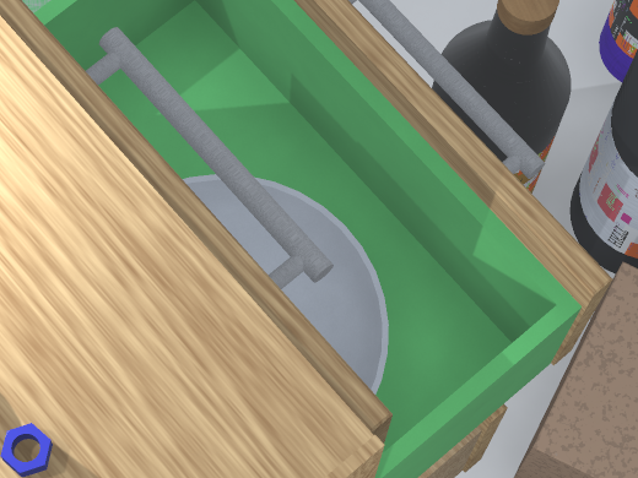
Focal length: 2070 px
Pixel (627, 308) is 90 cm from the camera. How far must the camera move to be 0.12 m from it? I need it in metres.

0.78

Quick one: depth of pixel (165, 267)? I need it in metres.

0.565

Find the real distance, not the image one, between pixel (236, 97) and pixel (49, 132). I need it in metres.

0.217

